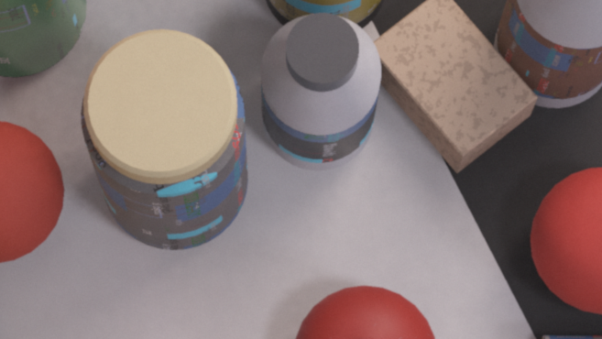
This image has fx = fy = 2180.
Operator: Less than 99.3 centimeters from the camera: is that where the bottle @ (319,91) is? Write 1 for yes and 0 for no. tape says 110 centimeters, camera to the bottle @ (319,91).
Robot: 0
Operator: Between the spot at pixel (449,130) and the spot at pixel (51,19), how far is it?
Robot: 22 centimeters
